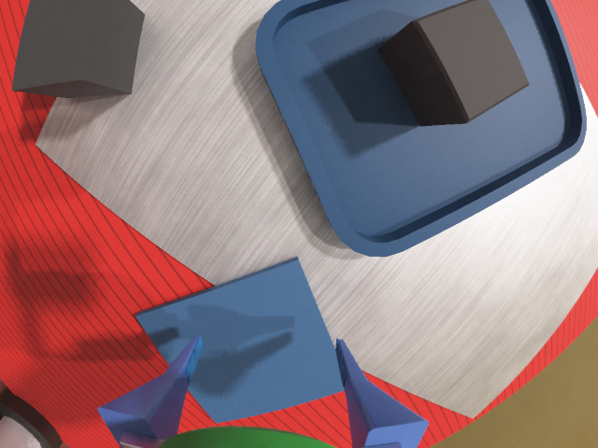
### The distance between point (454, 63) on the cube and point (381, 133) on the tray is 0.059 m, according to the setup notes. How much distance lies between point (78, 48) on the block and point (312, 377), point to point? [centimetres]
About 23.1cm

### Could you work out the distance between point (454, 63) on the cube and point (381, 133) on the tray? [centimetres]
5.9cm

